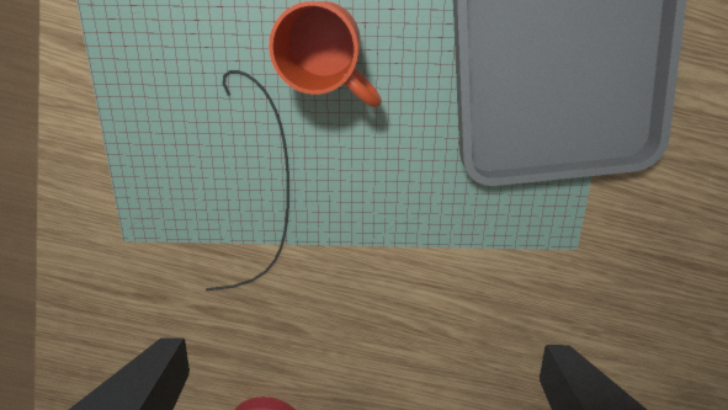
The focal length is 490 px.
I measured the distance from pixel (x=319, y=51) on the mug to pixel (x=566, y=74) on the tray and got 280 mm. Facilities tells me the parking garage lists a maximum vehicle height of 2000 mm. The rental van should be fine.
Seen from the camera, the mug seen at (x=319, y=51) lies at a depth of 546 mm.
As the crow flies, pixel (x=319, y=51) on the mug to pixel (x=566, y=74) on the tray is 280 mm.
